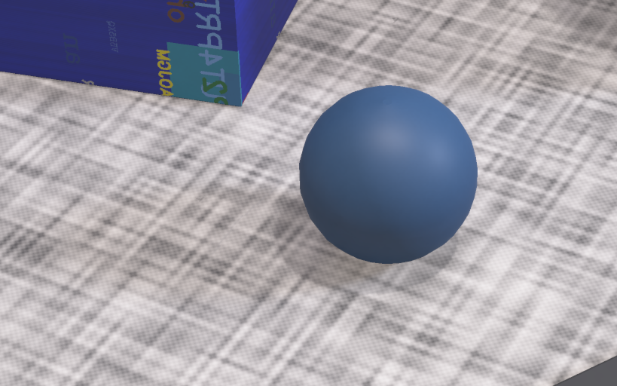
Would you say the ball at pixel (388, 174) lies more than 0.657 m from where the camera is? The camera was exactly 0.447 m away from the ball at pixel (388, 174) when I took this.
No

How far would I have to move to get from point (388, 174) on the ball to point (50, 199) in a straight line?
0.1 m

